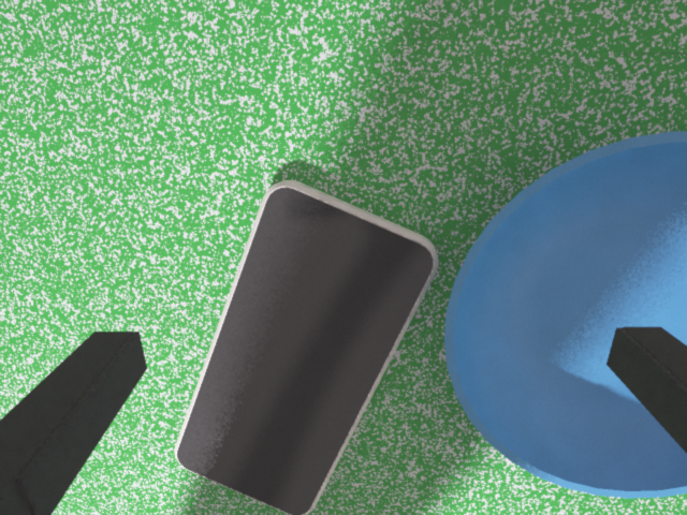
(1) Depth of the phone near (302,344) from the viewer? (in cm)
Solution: Along the camera's viewing axis, the phone near (302,344) is 18.1 cm out.
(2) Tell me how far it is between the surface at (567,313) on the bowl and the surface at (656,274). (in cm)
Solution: In the real scene, the surface at (567,313) on the bowl and the surface at (656,274) are separated by 3.3 cm, point to point.
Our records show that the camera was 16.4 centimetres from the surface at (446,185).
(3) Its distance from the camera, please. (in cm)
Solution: In camera coordinates, the surface at (446,185) has a depth of 16.4 cm.
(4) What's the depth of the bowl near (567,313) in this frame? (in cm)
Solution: The depth of the bowl near (567,313) is 16.8 cm.
